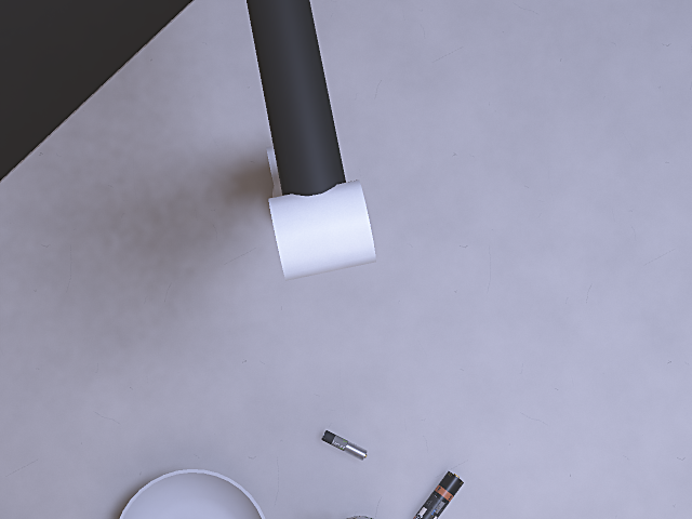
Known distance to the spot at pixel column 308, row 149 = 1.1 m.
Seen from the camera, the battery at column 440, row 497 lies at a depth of 1.663 m.
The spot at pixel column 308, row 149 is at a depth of 1.1 m.
